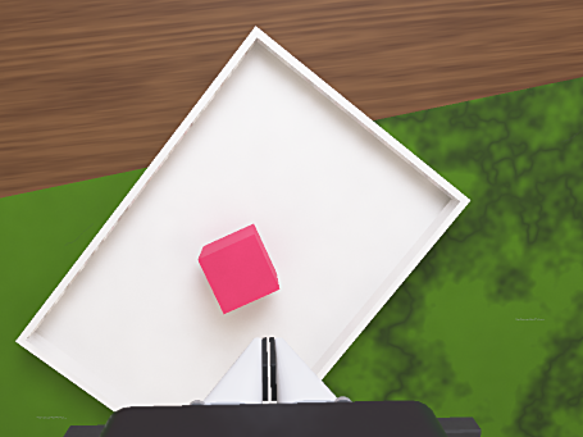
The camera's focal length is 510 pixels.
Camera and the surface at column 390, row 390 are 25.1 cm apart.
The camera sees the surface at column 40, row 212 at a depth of 22.4 cm.
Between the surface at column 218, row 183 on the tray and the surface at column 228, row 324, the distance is 6.5 cm.
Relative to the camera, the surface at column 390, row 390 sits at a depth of 25.1 cm.
